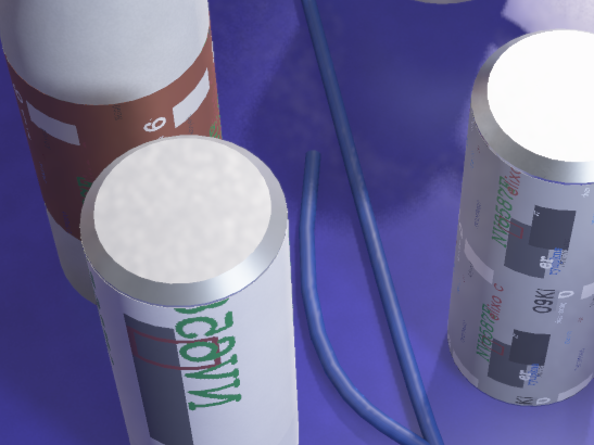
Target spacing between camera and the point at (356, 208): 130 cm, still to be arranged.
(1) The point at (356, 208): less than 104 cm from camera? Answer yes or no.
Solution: yes
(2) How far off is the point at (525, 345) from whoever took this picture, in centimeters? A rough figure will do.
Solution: ~50 cm
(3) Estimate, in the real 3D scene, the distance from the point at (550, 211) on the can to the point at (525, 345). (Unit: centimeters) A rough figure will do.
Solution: ~7 cm
